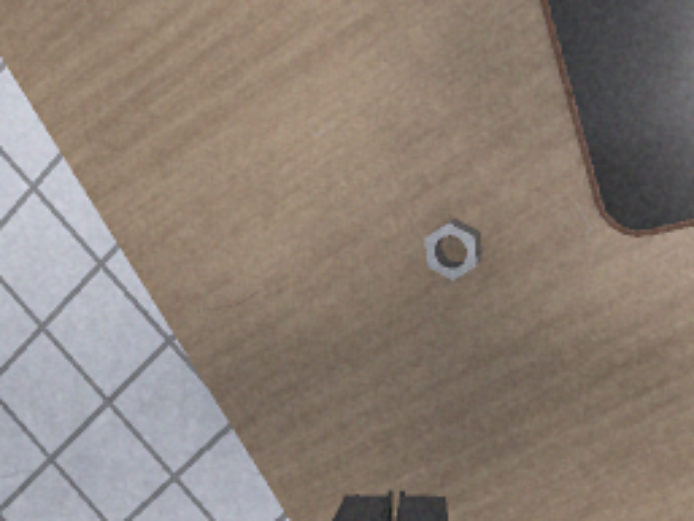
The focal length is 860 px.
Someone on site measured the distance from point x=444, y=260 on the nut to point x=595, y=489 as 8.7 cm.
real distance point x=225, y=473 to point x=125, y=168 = 11.1 cm
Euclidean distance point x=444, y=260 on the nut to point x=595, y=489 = 8.7 cm
